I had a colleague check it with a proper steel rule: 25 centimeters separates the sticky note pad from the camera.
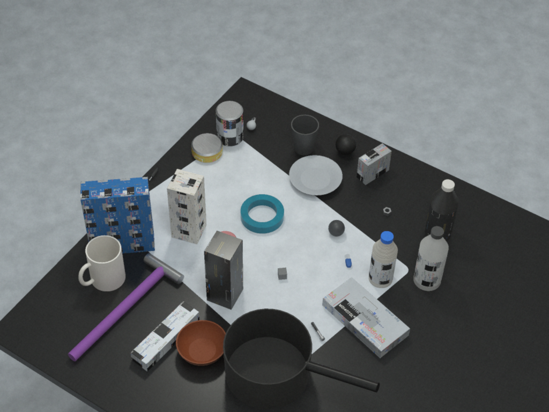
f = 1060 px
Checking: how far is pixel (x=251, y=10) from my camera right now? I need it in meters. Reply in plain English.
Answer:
I'd say 4.29 m.
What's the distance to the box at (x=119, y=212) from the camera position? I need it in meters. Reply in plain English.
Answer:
I'd estimate 2.56 m.
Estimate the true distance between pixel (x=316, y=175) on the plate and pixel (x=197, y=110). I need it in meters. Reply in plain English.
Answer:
I'd say 1.17 m.
